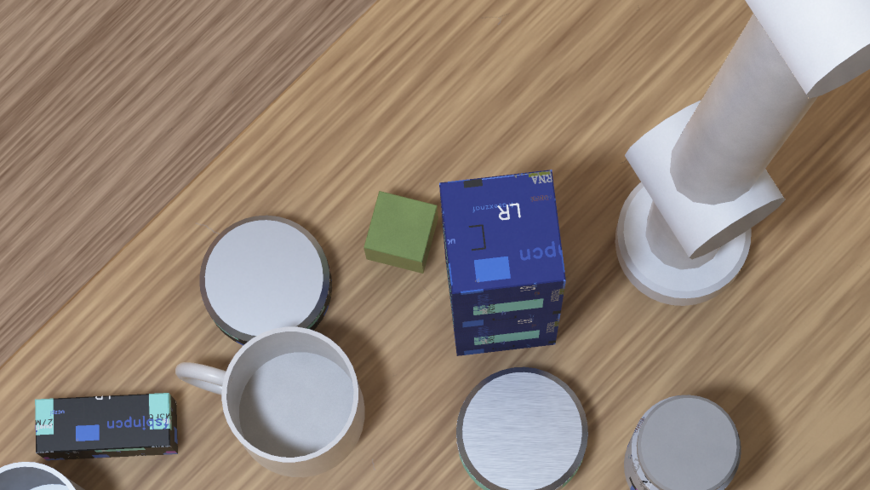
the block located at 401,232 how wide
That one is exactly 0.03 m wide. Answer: 0.03 m
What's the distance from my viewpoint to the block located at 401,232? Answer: 1.19 m
